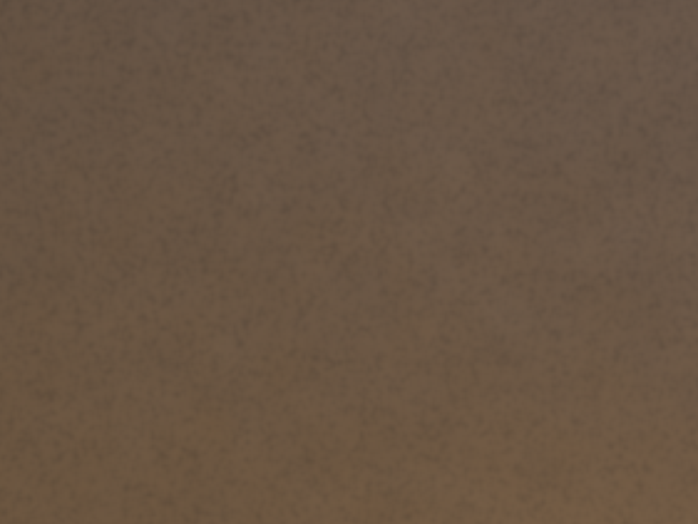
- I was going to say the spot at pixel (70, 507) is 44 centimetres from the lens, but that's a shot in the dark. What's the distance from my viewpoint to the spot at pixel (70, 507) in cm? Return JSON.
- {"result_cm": 53.3}
